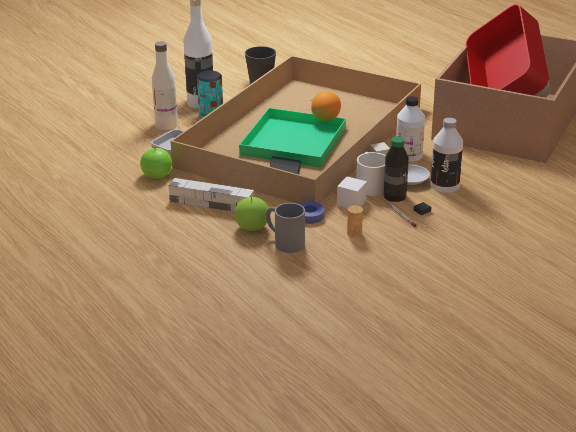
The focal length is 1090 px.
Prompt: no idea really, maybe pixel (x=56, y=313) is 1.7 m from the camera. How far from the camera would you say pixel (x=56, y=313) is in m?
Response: 2.19 m

